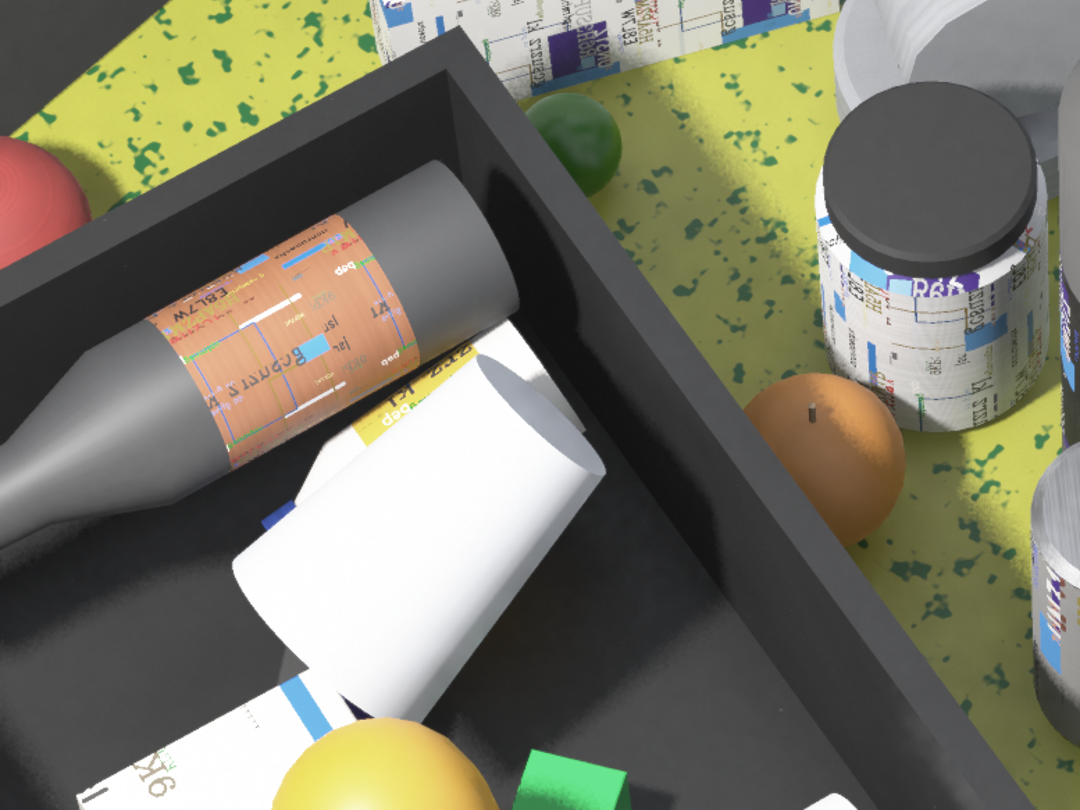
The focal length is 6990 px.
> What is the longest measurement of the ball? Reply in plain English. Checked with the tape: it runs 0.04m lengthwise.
Based on your figure, 0.04m.
